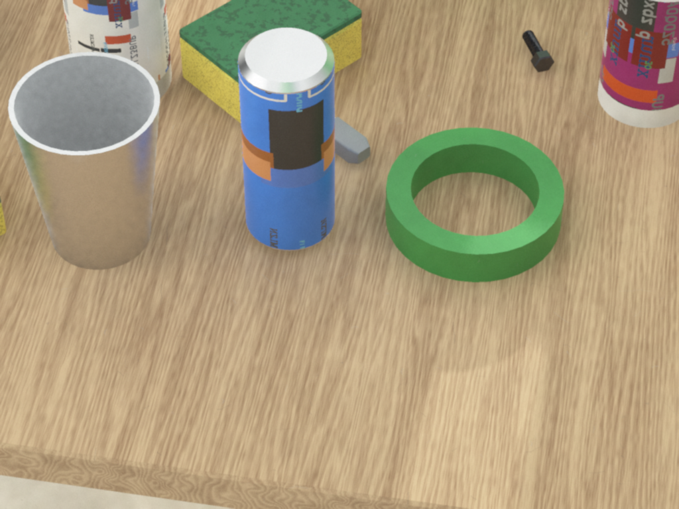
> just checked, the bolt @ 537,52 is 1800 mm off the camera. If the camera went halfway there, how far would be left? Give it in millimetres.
900 mm.
